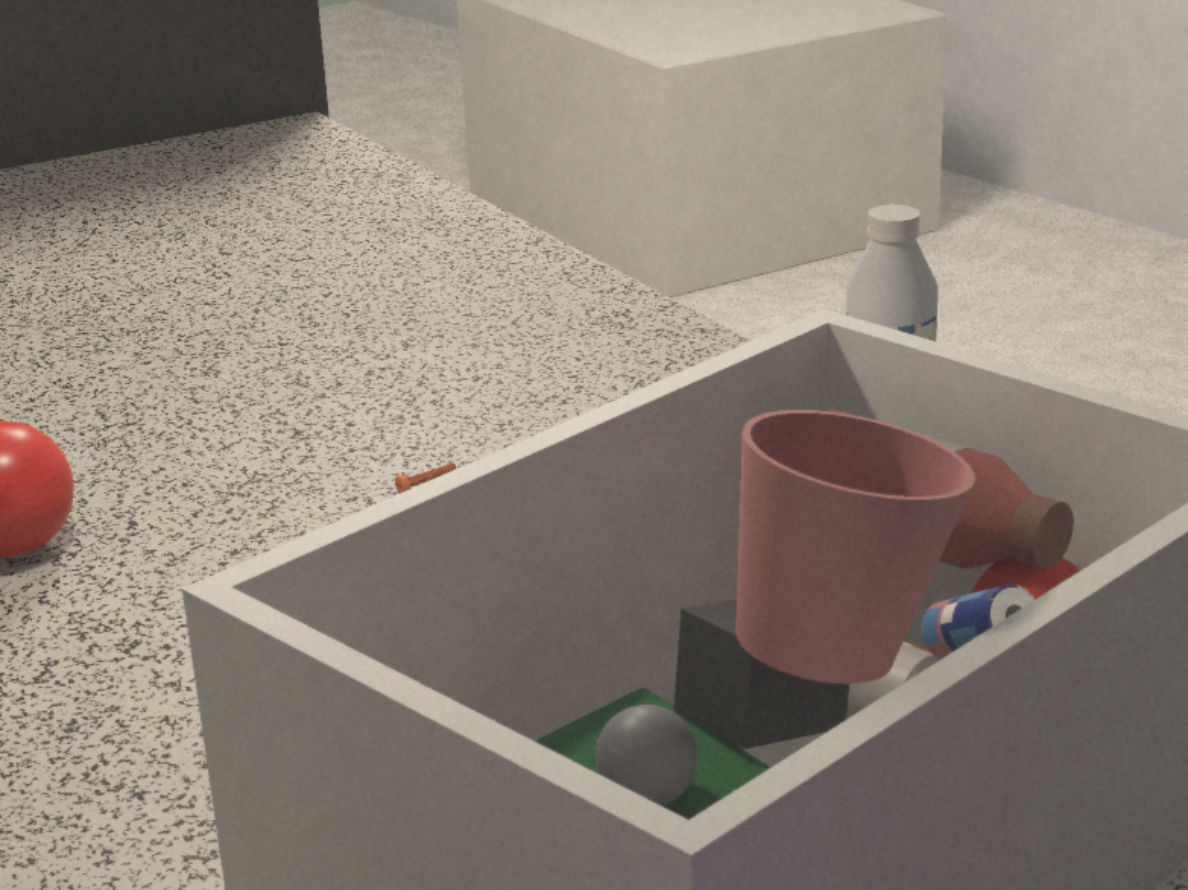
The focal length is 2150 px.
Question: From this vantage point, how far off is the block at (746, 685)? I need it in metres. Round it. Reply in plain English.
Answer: Roughly 0.85 m from the viewpoint.

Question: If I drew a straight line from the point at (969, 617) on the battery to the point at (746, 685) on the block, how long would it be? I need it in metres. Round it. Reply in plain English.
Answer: 0.1 m

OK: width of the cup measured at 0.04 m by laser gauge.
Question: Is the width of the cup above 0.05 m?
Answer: no

